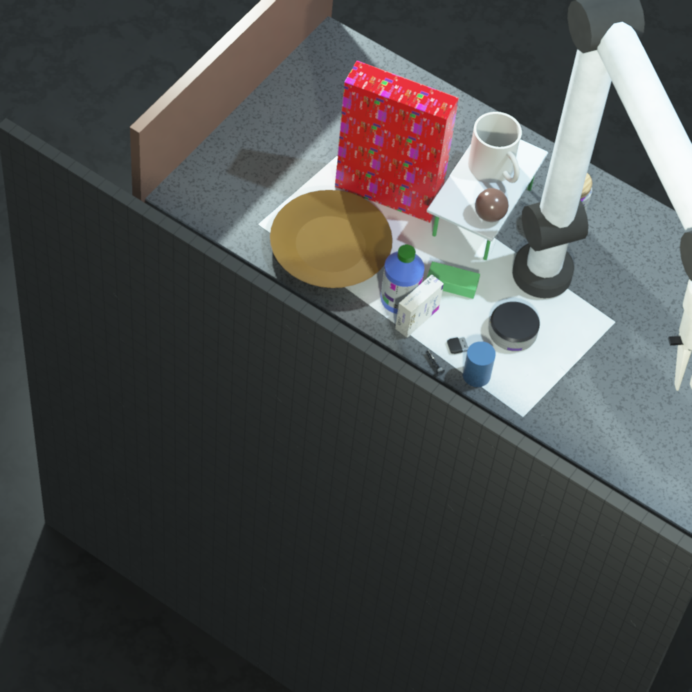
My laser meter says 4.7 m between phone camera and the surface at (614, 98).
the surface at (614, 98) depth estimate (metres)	4.7
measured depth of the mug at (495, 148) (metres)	3.39
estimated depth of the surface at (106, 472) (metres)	3.61
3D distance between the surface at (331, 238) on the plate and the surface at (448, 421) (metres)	0.78
